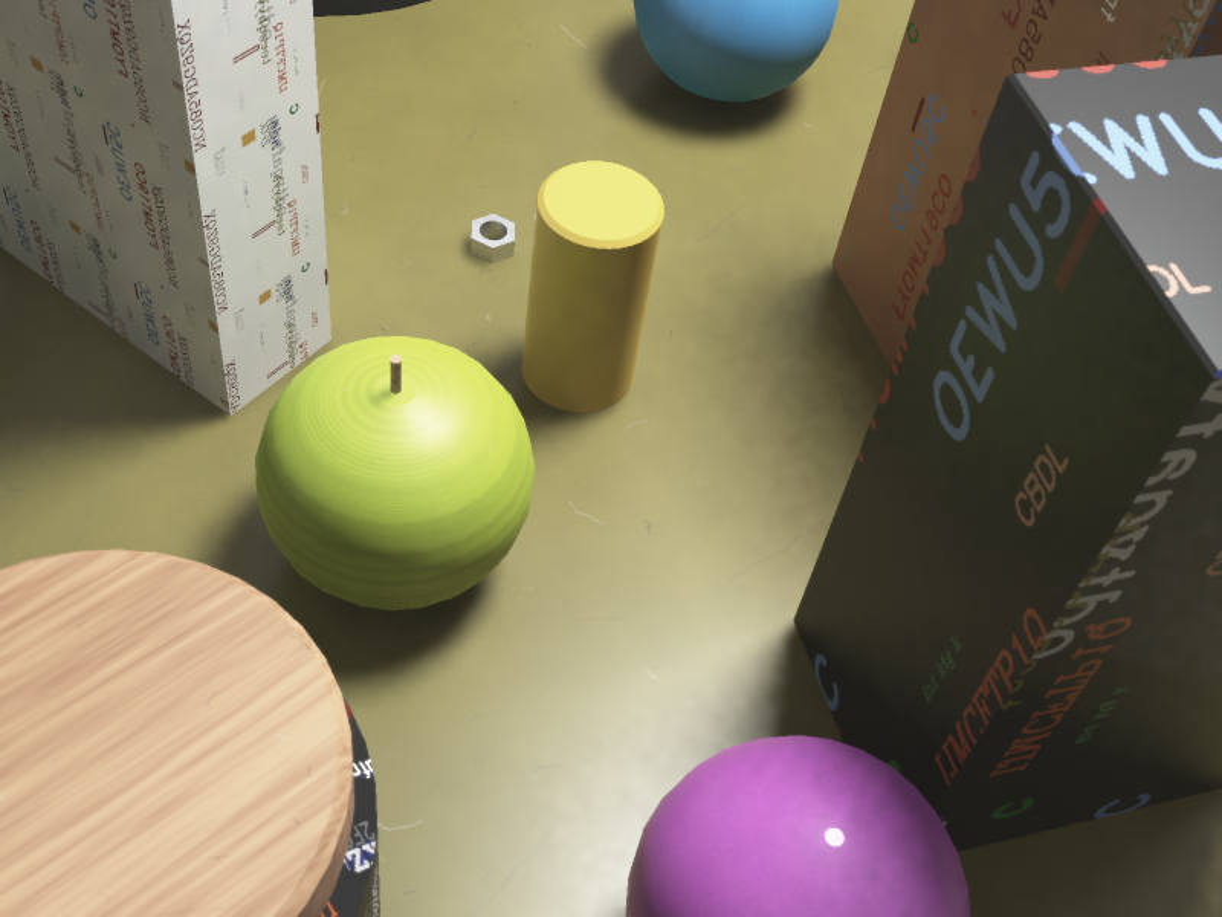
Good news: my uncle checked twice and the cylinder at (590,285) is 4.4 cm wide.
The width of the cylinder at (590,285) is 4.4 cm.
